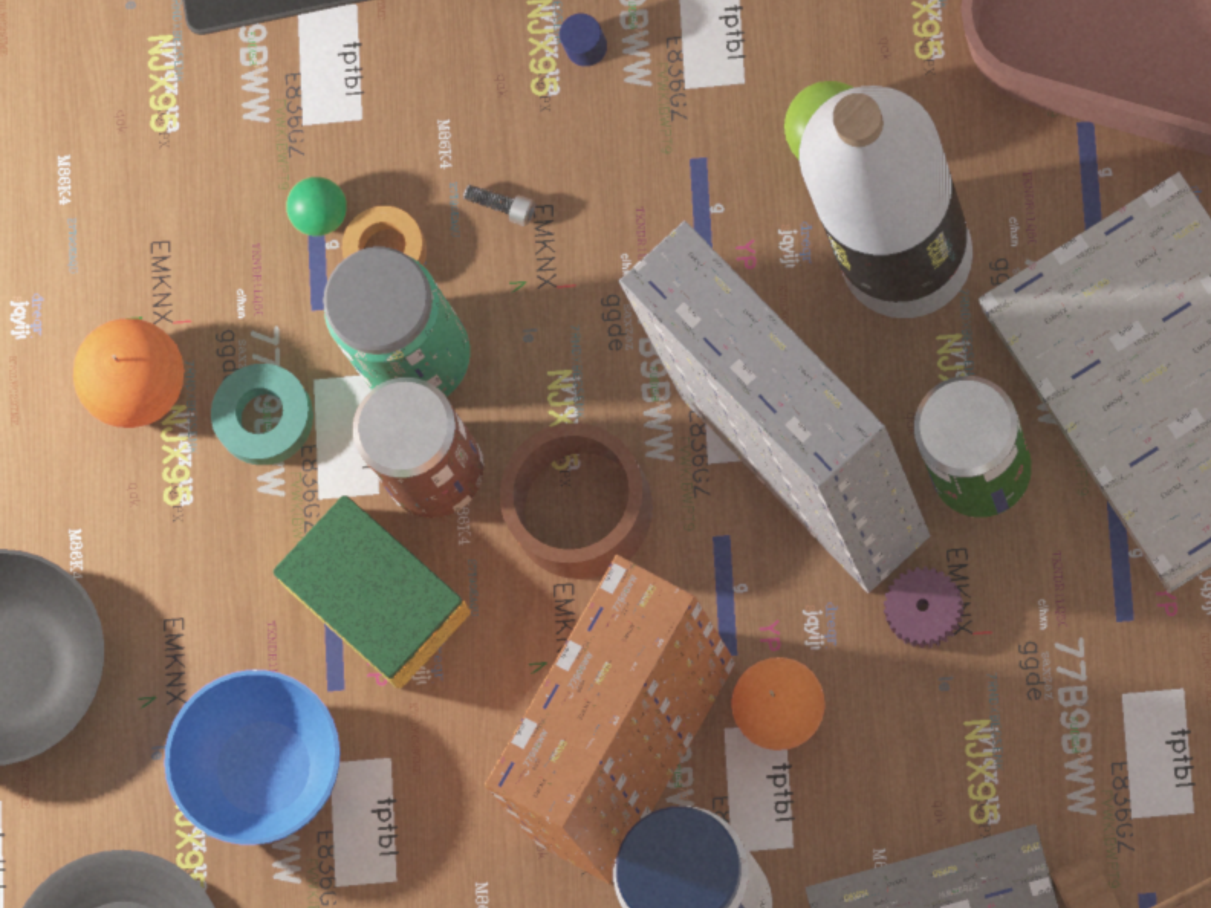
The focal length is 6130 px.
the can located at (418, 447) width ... 6 cm
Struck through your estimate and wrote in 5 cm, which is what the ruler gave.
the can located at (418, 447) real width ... 5 cm
